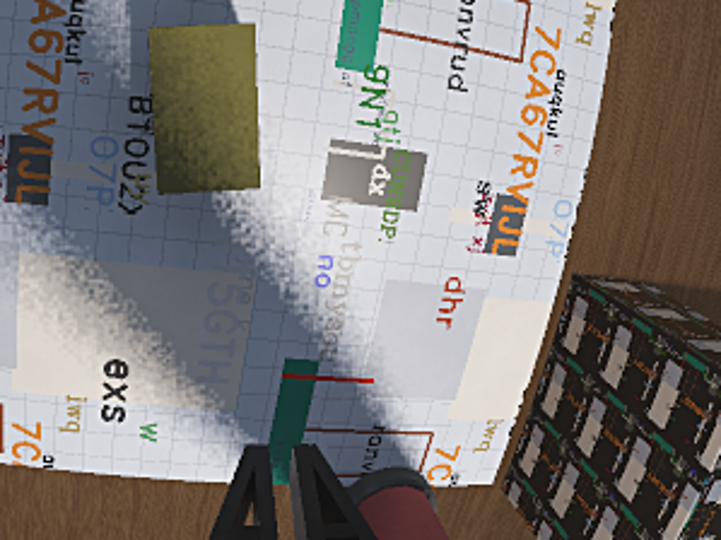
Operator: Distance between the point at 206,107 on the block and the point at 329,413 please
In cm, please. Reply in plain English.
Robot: Approximately 27.1 centimeters.
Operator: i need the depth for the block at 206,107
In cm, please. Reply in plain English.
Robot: Around 35.5 centimeters.
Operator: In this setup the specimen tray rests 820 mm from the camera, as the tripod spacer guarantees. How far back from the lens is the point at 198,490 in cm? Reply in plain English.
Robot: 156.8 centimeters, roughly.
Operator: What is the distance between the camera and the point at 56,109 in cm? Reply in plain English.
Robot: Looks like 38.8 centimeters.
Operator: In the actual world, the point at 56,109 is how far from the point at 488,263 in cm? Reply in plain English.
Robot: 33.7 centimeters or so.
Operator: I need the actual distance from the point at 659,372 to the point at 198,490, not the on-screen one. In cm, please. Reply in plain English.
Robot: It's about 112 centimeters.
